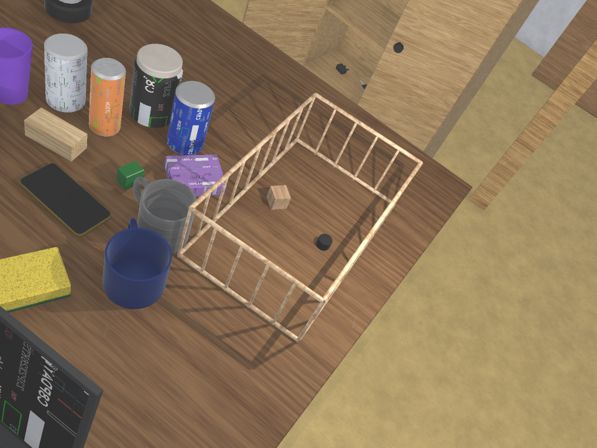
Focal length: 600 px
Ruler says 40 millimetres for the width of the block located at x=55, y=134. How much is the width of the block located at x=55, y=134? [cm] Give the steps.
Actual size = 4.0 cm (from the question)
There's nothing to calculate: the width is 4.0 cm.
